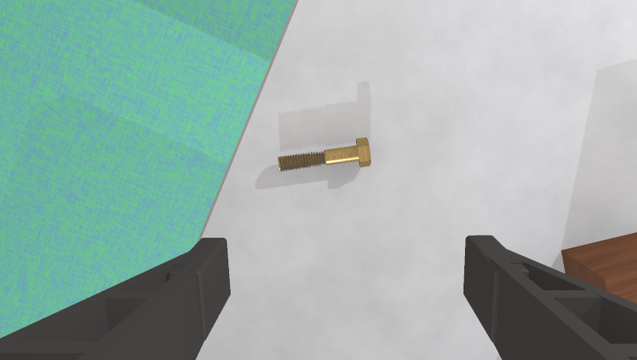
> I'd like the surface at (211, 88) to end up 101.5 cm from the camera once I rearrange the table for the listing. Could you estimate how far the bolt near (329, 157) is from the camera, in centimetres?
26.5 cm
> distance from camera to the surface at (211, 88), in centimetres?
95.8 cm
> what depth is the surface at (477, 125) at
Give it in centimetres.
27.2 cm
